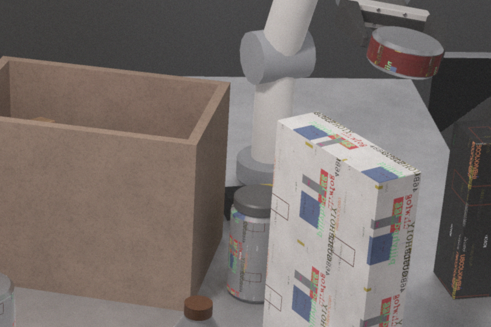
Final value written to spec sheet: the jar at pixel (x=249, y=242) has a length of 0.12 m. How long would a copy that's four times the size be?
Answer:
It works out to 0.48 m.
